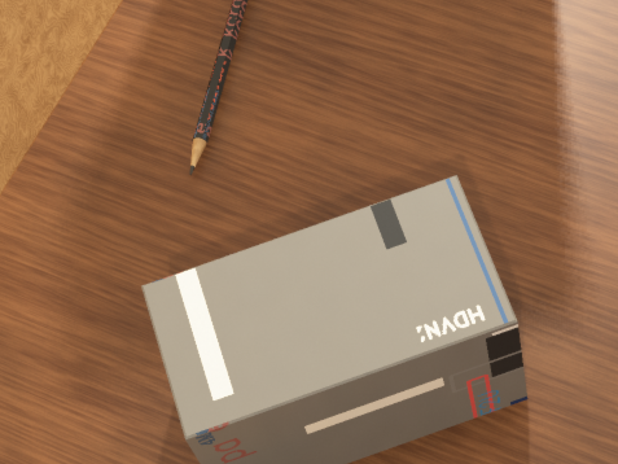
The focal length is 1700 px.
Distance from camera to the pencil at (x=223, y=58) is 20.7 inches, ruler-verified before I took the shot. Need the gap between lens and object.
20.7 inches
